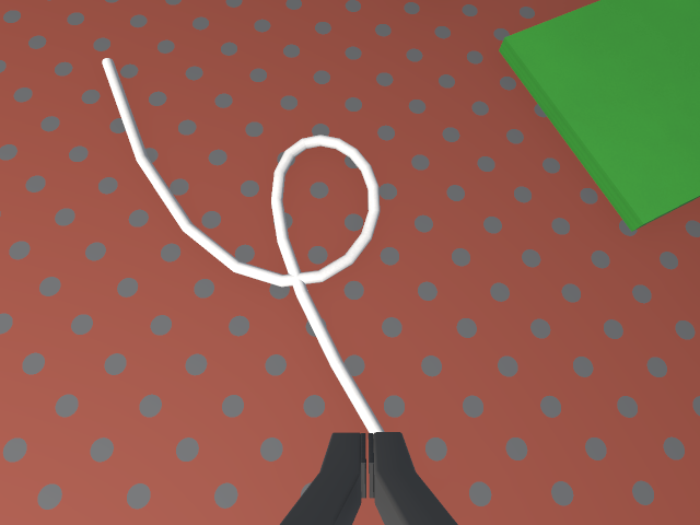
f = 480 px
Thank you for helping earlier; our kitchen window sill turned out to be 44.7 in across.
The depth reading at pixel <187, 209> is 7 in.
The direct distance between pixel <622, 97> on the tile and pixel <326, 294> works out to 5.8 in.
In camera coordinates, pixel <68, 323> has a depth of 6.4 in.
